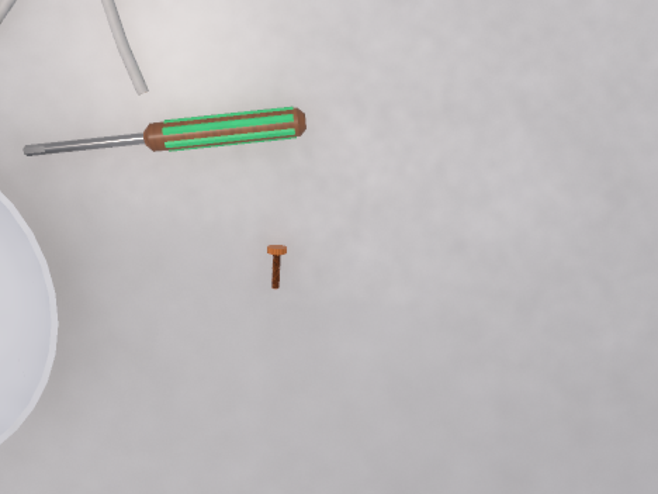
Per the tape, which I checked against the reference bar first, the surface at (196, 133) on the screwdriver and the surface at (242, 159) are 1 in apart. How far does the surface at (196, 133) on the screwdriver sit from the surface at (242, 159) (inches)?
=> 1 in
